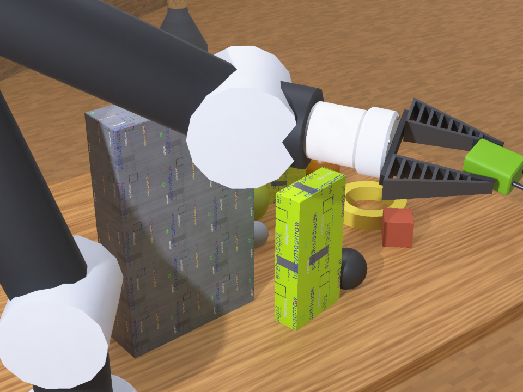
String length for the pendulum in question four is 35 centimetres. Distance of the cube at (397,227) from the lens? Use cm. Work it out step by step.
Real span ≈ 4.5 cm
Endpoints: (382, 226), (413, 228)
Apparent span = √((413 − 382)² + (228 − 226)²) = 31 px
Focal length ≈ 860 px
Distance = focal length × real span / apparent span = 860 × 4.5 / 31 = 124.8 cm
